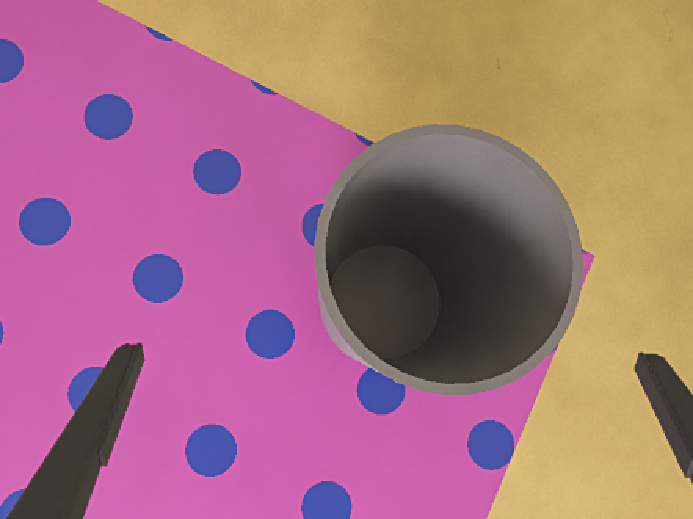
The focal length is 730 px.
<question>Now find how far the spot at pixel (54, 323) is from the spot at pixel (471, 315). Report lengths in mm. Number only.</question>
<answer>163</answer>
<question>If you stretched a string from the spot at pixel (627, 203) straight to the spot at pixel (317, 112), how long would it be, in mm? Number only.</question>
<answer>146</answer>
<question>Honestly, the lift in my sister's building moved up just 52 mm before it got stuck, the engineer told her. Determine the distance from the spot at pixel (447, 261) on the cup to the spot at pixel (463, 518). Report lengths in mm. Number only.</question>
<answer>105</answer>
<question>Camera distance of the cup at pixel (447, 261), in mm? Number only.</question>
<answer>288</answer>
